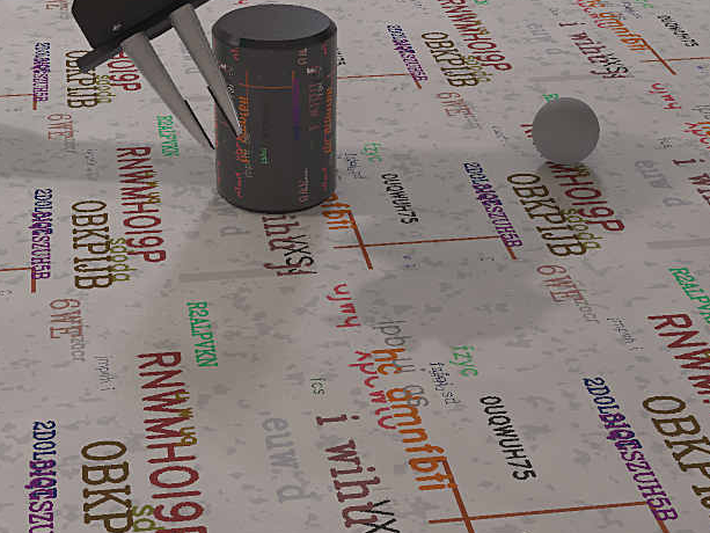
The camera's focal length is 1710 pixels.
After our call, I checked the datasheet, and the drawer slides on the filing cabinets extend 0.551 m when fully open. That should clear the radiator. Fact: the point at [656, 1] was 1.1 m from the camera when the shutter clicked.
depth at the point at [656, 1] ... 1.1 m.
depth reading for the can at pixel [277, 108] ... 0.784 m.
